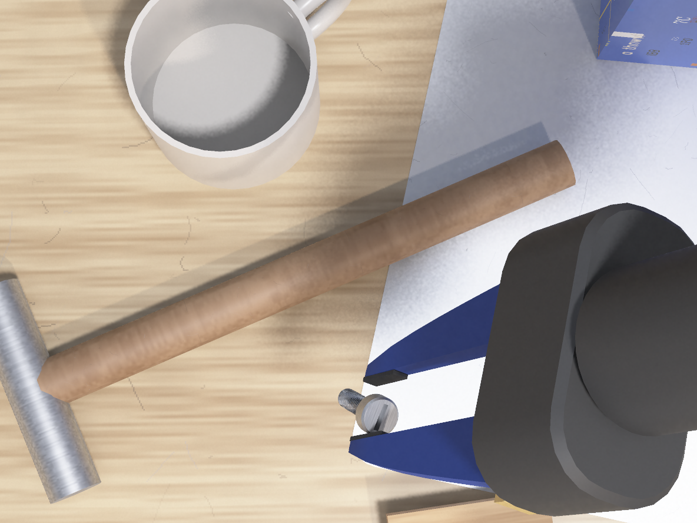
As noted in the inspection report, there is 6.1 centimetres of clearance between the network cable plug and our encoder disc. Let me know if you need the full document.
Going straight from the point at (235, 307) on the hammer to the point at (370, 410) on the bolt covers 20.9 centimetres.
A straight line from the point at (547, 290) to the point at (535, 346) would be 1.8 centimetres long.
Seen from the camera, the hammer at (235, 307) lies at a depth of 78.5 centimetres.
